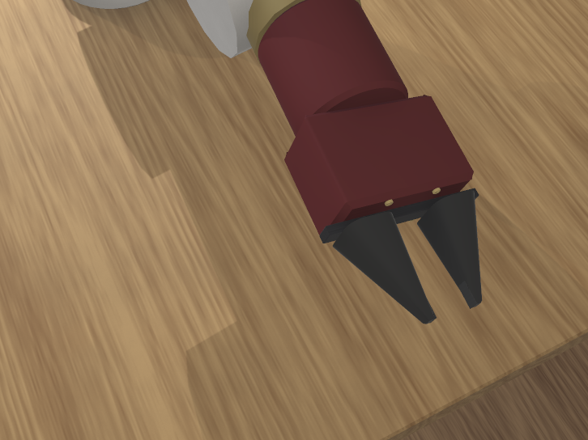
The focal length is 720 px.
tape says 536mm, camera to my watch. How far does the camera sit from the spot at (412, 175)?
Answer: 411mm
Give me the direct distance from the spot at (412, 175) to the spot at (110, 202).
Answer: 287mm
